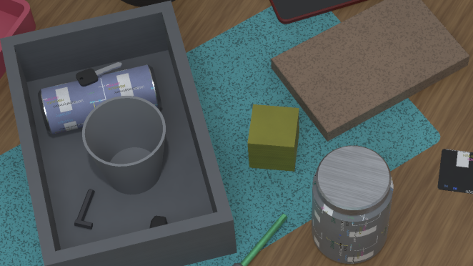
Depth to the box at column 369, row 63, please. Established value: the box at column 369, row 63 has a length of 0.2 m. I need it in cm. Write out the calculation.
Actual span ≈ 20.0 cm (from the question)
Edge pixels: (297, 101), (441, 22)
Span in the image = √((441 − 297)² + (101 − 22)²) = 164 px
Focal length ≈ 1190 px
Distance = focal length × actual span / span in the image = 1190 × 20.0 / 164 = 145.1 cm
